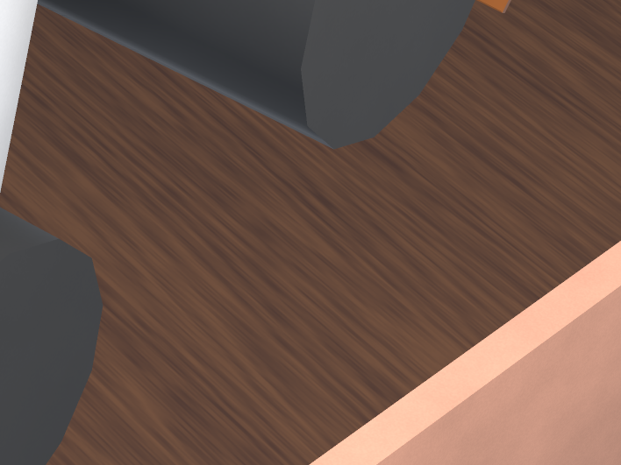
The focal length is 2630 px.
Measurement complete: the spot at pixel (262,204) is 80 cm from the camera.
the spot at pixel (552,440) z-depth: 62 cm
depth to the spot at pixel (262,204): 80 cm
